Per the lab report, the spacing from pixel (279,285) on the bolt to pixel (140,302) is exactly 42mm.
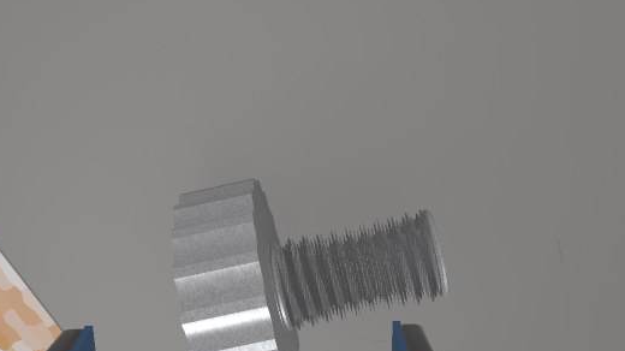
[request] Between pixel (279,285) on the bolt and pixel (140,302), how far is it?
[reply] 42mm
